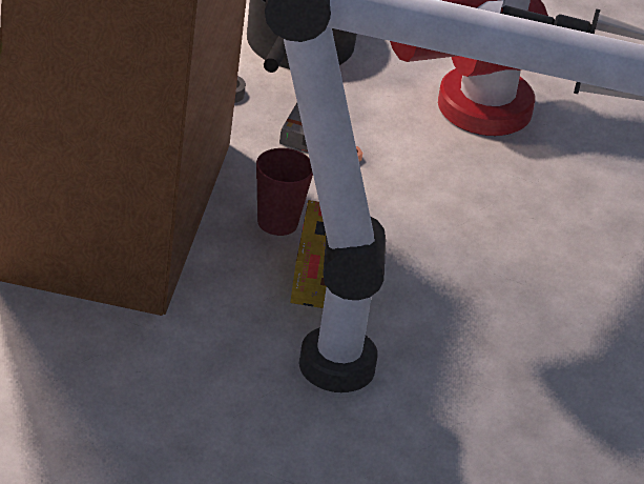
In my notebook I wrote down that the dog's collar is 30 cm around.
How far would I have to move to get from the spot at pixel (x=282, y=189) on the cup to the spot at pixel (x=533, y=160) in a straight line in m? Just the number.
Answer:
0.45
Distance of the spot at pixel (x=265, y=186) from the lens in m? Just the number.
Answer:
3.31
